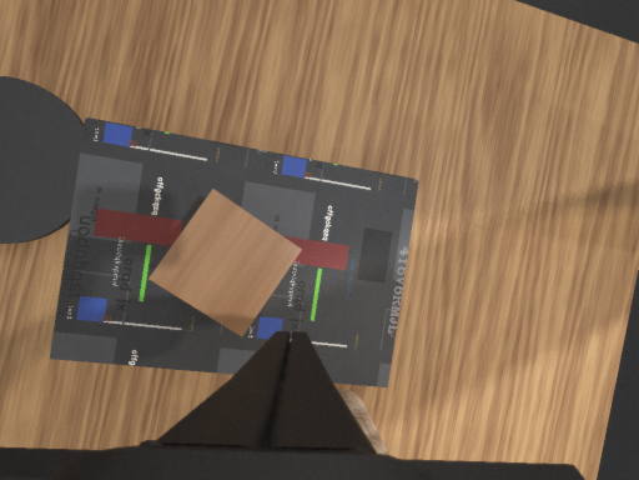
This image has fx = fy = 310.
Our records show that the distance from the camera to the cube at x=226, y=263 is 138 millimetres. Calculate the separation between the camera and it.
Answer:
138 millimetres
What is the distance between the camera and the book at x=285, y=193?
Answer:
188 millimetres
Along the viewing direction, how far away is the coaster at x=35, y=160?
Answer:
199 millimetres
